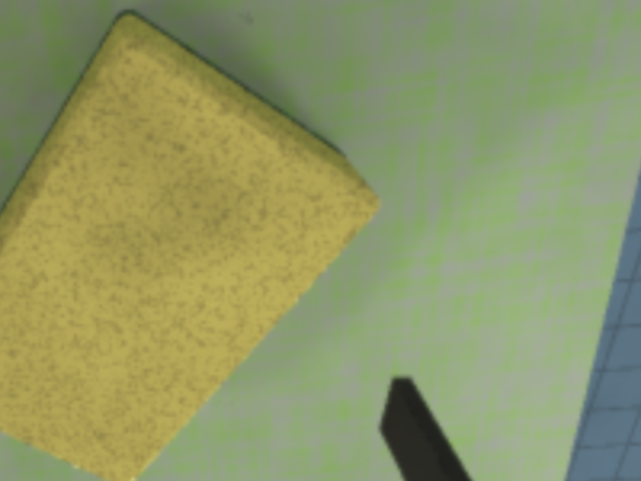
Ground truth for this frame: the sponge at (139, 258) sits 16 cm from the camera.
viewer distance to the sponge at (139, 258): 16 cm.
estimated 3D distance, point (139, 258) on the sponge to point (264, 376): 8 cm.
